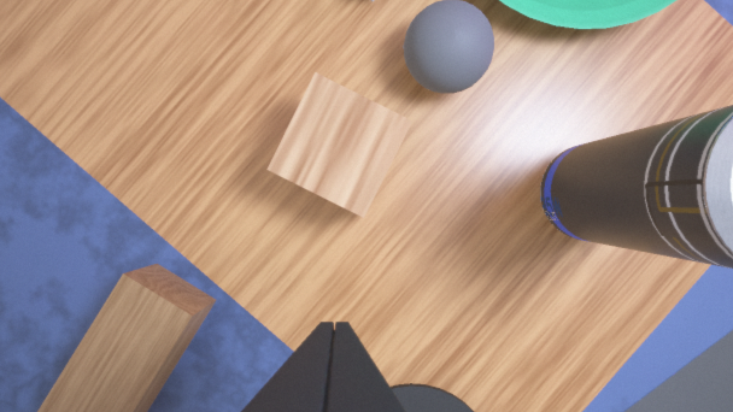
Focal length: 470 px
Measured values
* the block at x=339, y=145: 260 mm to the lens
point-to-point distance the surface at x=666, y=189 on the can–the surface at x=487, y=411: 208 mm.
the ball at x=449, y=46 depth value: 265 mm.
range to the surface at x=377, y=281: 322 mm.
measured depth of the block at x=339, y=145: 260 mm.
